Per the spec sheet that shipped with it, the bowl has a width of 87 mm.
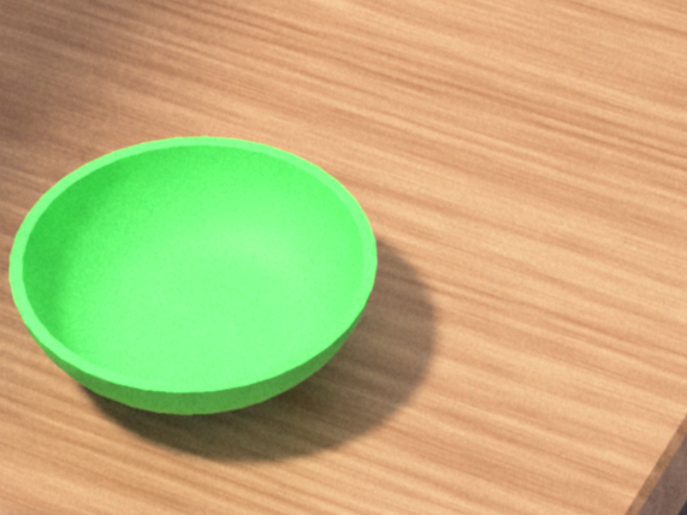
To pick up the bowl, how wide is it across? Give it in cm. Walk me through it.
Physical span ≈ 8.7 cm (from the question)
So the width is 8.7 cm.
